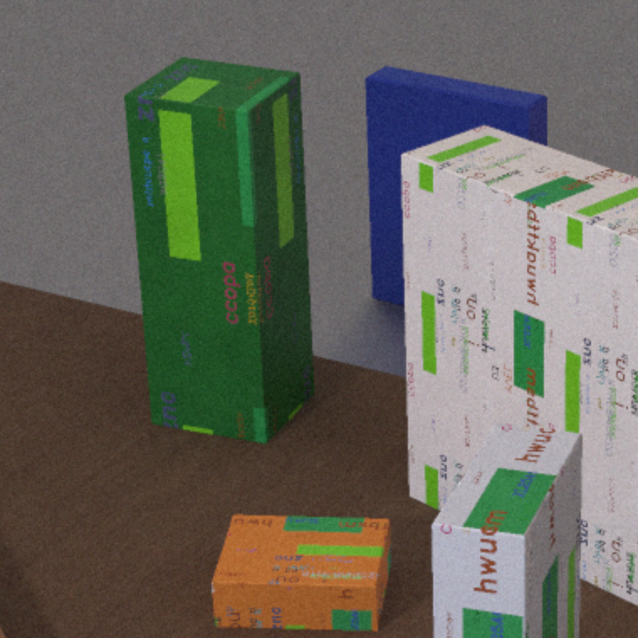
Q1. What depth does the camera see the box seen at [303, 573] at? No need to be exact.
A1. approximately 121cm

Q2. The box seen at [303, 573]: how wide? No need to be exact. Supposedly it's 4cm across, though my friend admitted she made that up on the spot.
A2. approximately 9cm

